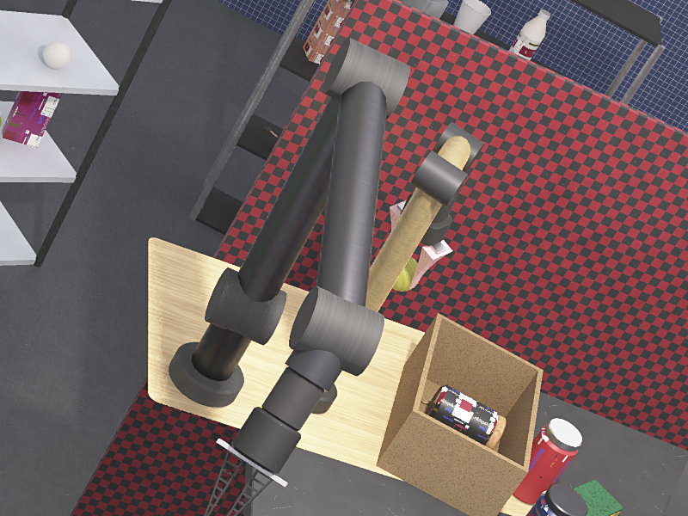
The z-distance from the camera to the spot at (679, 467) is 3.16 metres.
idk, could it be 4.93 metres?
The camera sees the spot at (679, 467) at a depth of 3.16 metres.
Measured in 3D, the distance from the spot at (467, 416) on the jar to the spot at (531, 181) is 0.6 metres.
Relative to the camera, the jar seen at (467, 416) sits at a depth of 2.84 metres.
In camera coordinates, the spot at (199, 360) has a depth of 2.64 metres.
